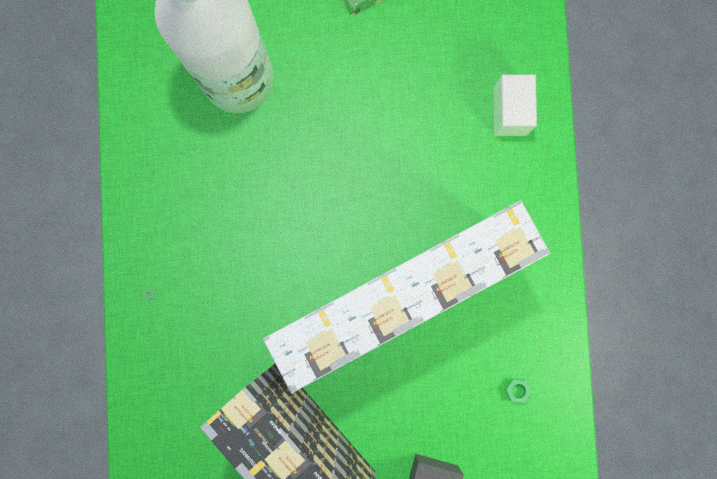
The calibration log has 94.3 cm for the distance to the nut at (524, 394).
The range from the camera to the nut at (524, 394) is 94.3 cm.
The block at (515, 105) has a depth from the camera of 91.8 cm.
